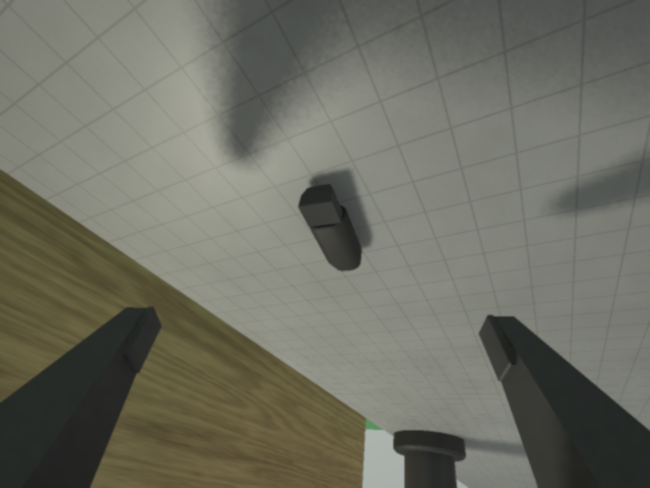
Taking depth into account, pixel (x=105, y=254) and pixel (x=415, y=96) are 534 millimeters apart.
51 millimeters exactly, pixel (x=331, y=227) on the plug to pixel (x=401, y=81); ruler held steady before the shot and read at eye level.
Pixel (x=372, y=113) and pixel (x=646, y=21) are 61 millimeters apart.
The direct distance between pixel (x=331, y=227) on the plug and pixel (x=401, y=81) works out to 51 millimeters.
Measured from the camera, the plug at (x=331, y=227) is 120 millimeters away.
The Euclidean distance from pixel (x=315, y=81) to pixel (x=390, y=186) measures 43 millimeters.
